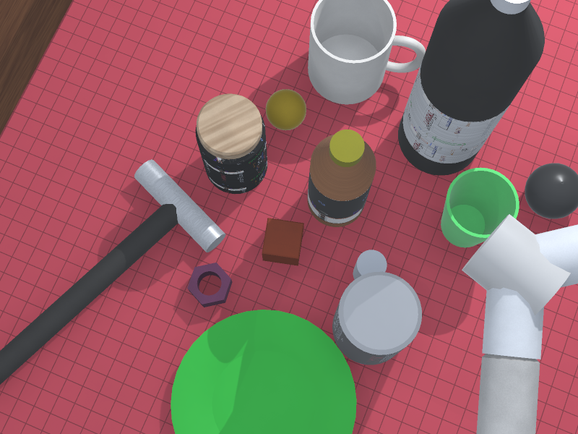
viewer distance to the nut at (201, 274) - 84.5 centimetres.
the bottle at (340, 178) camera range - 74.9 centimetres.
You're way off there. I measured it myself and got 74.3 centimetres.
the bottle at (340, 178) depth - 74.3 centimetres.
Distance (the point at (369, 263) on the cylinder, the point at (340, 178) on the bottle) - 11 centimetres.
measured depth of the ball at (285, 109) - 85.9 centimetres.
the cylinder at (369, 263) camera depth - 81.3 centimetres.
